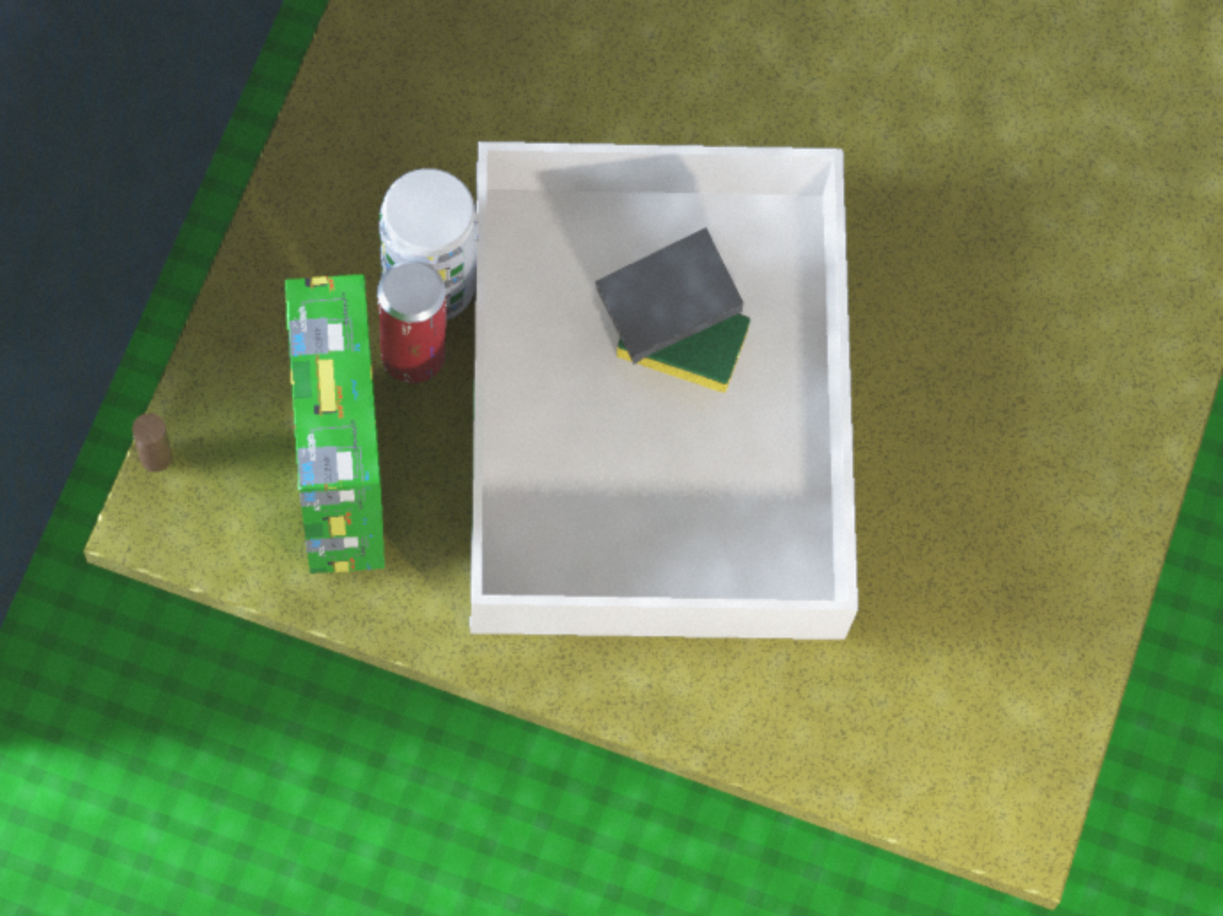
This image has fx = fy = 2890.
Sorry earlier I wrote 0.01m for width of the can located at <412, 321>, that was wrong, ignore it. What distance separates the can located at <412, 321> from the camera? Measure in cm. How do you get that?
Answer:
Actual size ≈ 5.0 cm
Opposite edges: (380, 322), (444, 322)
Size in the image = 444 - 380 = 64 px
Depth = focal length * actual size / size in the image = 2890 * 5.0 / 64 = 225.8 cm
